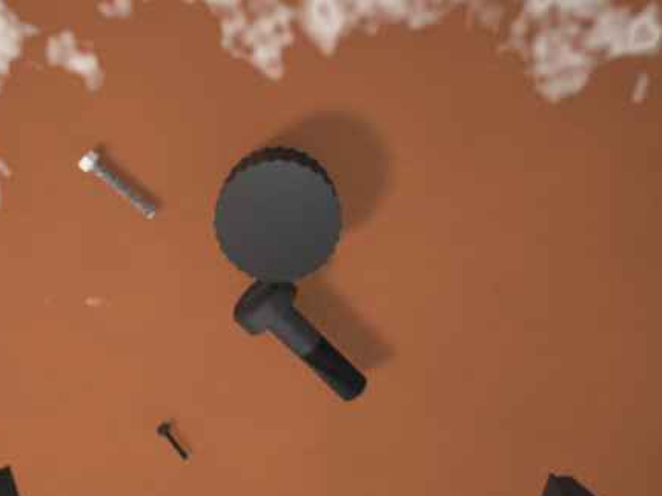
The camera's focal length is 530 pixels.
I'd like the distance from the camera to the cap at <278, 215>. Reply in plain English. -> The distance between the lens and the cap at <278, 215> is 8.3 inches.
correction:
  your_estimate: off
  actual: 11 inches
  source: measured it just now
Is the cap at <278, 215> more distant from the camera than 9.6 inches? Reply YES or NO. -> YES.
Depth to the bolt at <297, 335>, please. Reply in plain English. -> The depth of the bolt at <297, 335> is 12.3 inches.
